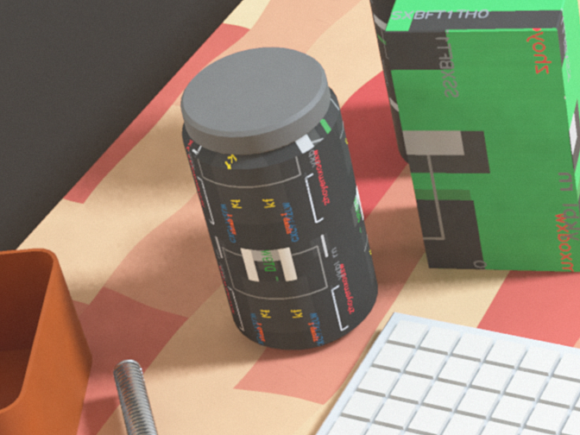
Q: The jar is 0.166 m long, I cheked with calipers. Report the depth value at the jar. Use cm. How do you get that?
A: Physical span = 16.6 cm (from the question)
Edges: (243, 51), (316, 346)
Span in the image = √((316 - 243)² + (346 - 51)²) = 304 px
Focal length ≈ 1940 px
Distance = focal length × physical span / span in the image = 1940 × 16.6 / 304 = 105.9 cm
